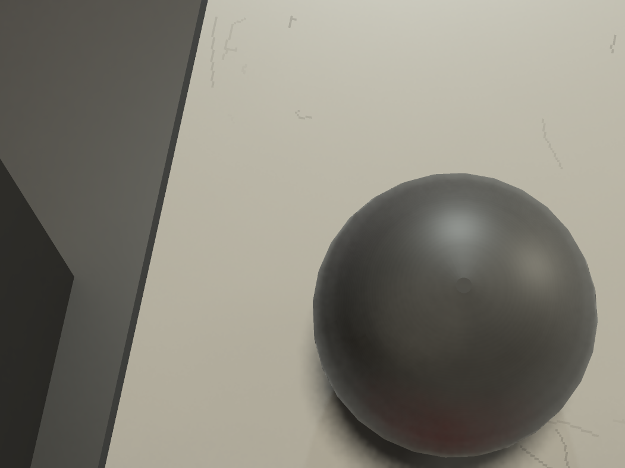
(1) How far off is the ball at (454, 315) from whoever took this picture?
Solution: approximately 408 mm
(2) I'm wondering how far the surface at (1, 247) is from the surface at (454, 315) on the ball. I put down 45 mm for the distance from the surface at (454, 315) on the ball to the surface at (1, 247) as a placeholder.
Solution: approximately 788 mm
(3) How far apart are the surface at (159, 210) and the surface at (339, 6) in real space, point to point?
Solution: approximately 72 mm
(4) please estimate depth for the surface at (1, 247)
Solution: approximately 1164 mm
